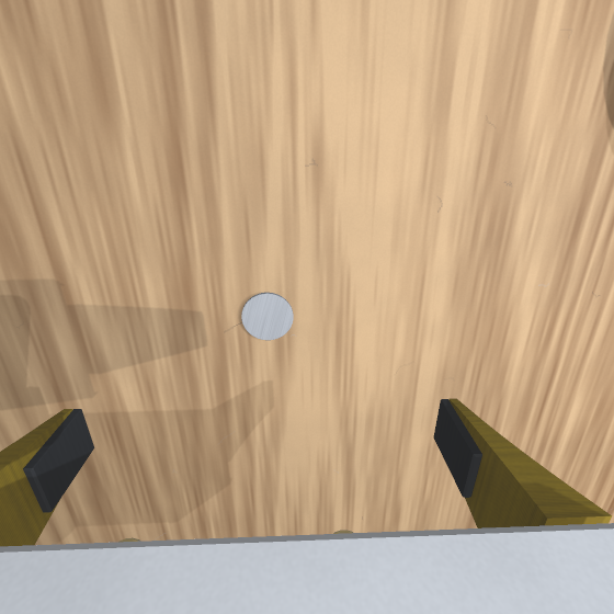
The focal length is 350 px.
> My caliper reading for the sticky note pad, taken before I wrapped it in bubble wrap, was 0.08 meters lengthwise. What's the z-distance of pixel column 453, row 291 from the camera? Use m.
0.176 meters
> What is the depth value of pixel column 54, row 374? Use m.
0.182 meters
